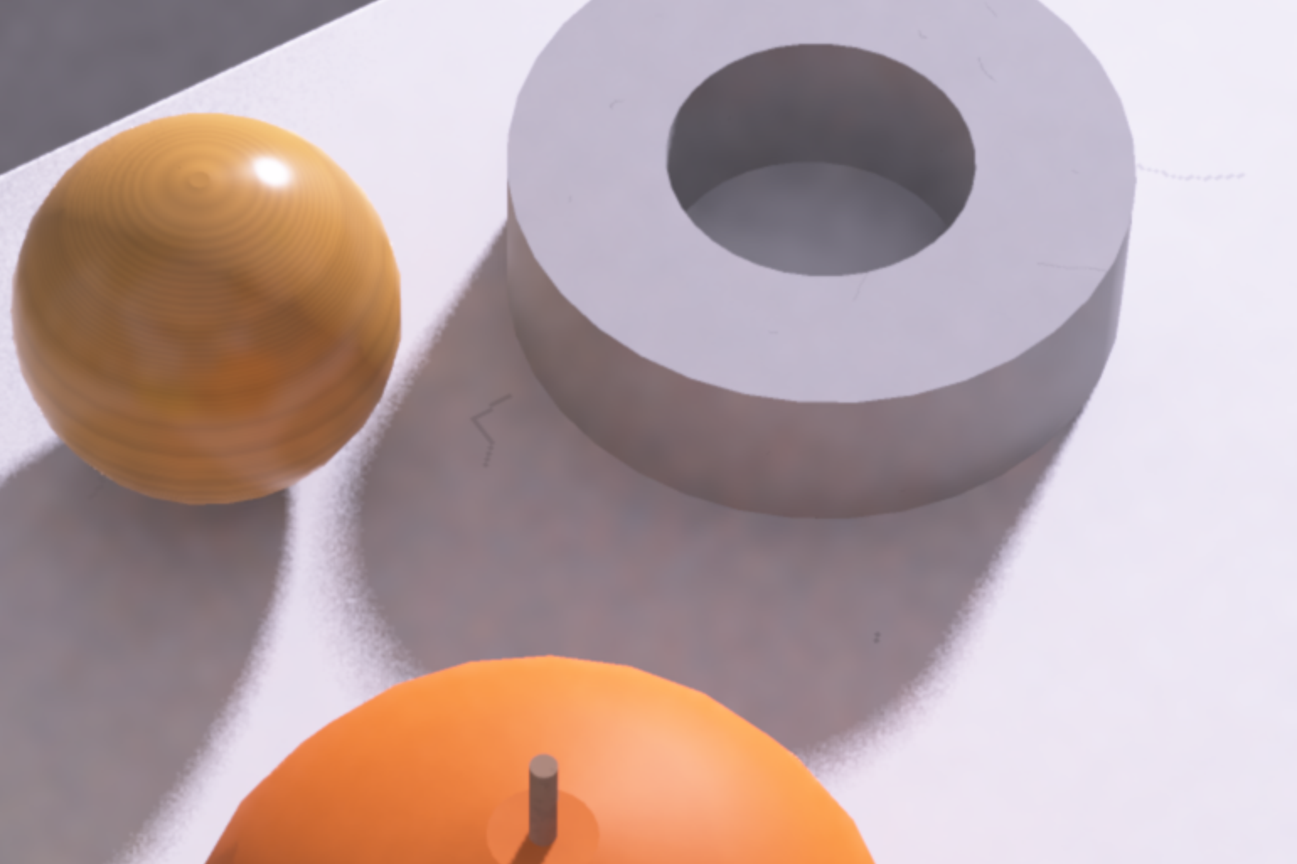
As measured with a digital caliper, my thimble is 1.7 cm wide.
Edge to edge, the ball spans 4 cm.
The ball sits 61 cm from the camera.
